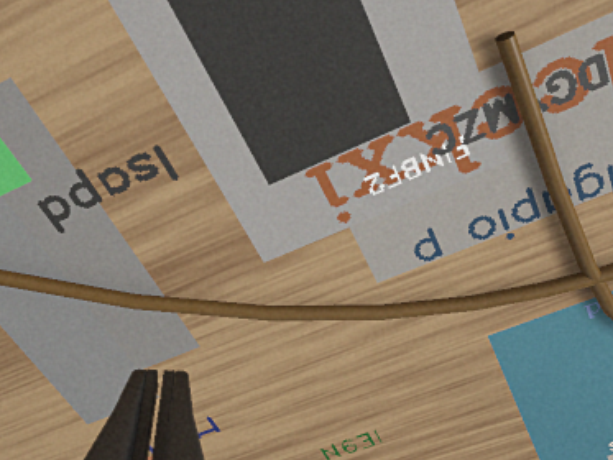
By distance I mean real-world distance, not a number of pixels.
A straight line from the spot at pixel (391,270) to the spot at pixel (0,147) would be 0.107m long.
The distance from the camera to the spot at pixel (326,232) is 0.173m.
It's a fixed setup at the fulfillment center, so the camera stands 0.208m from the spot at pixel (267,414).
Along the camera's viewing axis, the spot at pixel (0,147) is 0.149m out.
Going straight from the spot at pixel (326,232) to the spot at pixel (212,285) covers 0.034m.
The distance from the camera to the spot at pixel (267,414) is 0.208m.
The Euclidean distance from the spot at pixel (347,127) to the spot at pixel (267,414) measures 0.099m.
